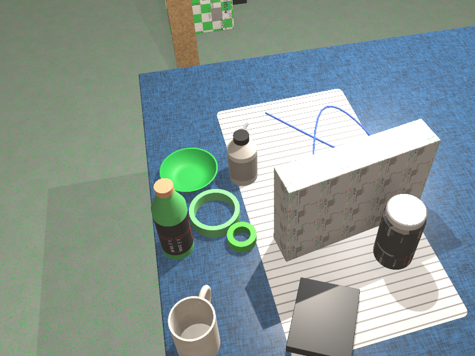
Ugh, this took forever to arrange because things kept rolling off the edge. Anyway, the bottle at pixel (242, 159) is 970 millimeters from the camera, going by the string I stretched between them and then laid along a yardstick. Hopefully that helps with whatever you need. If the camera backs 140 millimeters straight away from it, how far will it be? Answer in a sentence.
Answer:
That comes to 1110 millimeters.
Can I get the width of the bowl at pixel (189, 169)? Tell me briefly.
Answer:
114 millimeters wide.
